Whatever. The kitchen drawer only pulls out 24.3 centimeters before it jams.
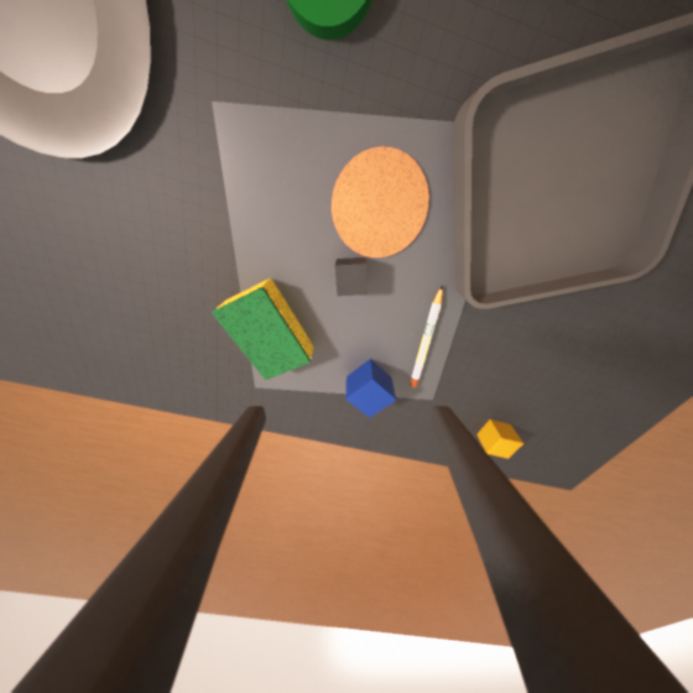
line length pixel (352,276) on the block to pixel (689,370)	48.5 centimeters.
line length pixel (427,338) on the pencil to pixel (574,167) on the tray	20.6 centimeters.
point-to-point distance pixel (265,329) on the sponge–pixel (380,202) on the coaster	17.9 centimeters.
